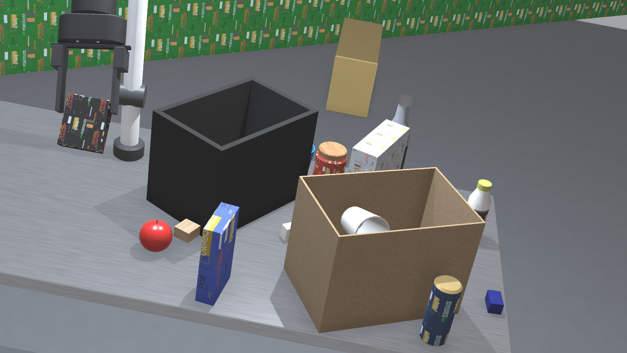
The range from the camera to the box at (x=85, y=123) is 1.48 metres.
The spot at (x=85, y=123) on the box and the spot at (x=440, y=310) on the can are 0.71 metres apart.
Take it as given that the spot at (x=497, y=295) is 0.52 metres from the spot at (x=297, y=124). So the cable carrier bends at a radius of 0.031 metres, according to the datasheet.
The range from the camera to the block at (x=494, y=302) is 1.7 metres.
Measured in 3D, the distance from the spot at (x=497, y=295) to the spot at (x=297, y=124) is 0.52 metres.
